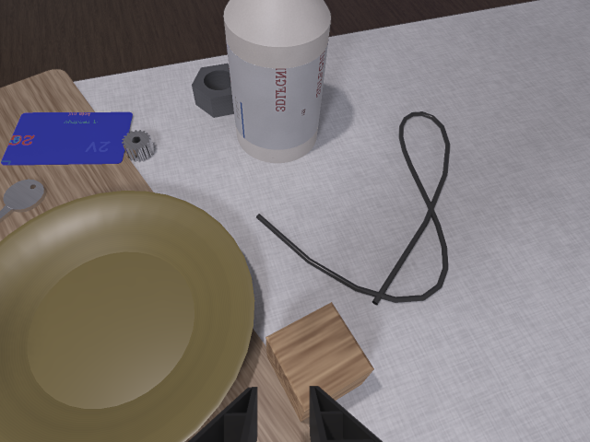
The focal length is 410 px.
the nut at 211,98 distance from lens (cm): 31.9
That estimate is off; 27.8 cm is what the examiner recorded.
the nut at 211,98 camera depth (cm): 27.8
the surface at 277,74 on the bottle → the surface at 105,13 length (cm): 175.2
